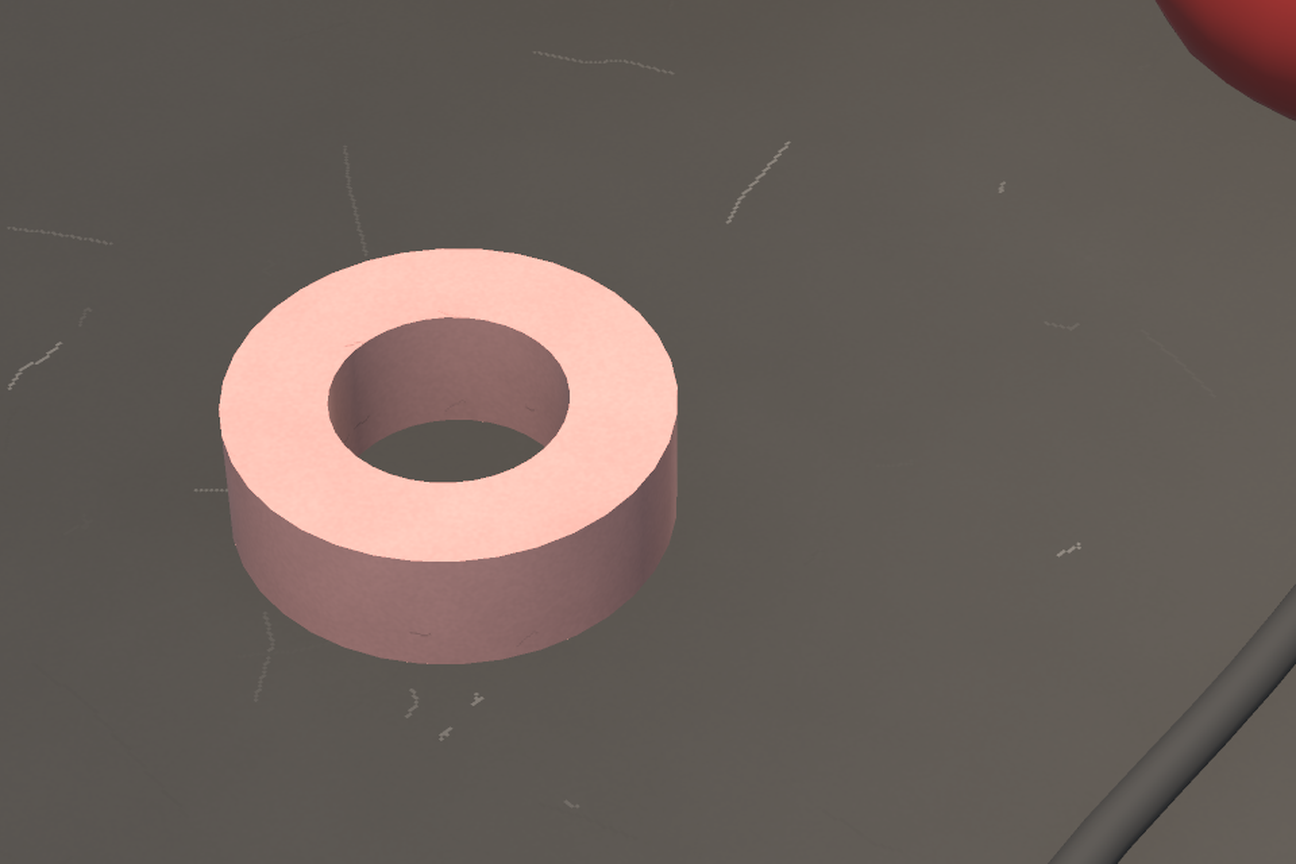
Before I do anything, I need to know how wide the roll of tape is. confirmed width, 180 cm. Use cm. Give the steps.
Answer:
180 cm can't be right, so I'll go by the picture.
Distance ~ 48.1 cm
Endpoints: (224, 456), (675, 456)
Size in the image = 675 - 224 = 451 px
Focal length ~ 3700 px
Physical size = distance * size in the image / focal length = 48.1 * 451 / 3700 = 5.9 cm
